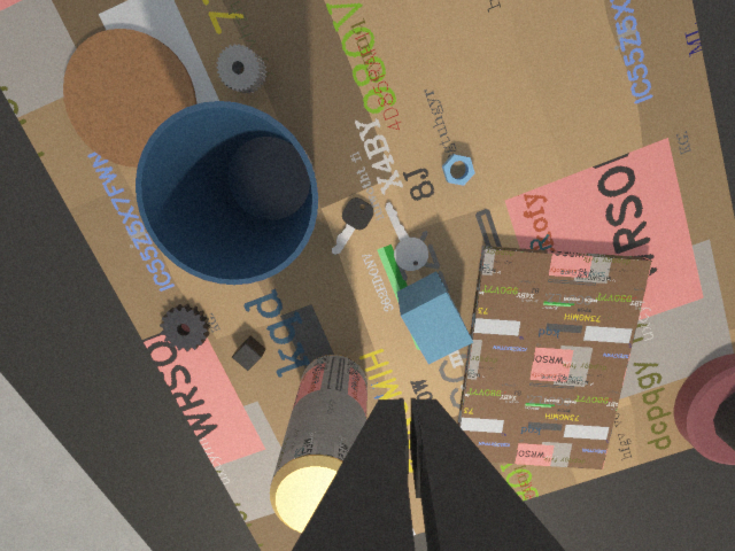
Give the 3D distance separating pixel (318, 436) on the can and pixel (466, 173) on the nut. about 20 cm
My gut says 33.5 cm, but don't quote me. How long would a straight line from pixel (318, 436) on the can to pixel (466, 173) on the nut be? about 20 cm
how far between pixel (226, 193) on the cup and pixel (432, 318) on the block about 16.6 cm
